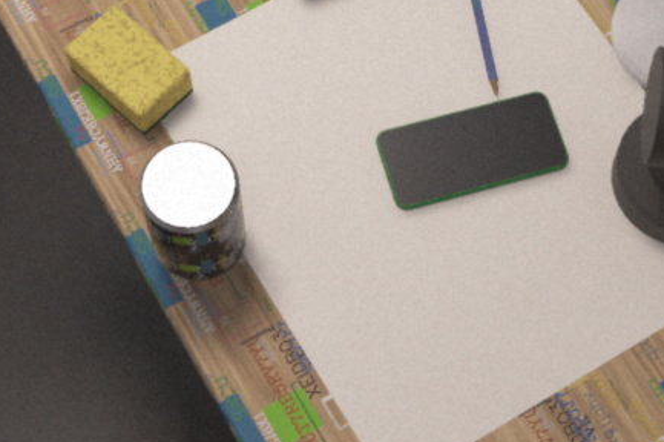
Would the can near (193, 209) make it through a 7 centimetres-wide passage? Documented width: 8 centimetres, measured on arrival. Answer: No
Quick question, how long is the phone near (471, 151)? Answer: 17 centimetres
